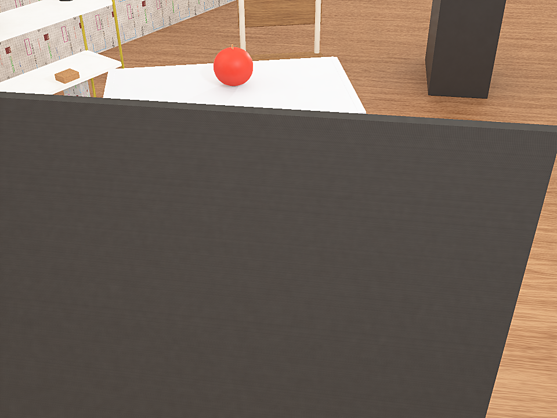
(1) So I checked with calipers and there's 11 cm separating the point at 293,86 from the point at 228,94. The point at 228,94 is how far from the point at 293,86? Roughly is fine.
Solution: 11 cm
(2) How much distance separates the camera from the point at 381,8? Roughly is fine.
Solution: 424 cm
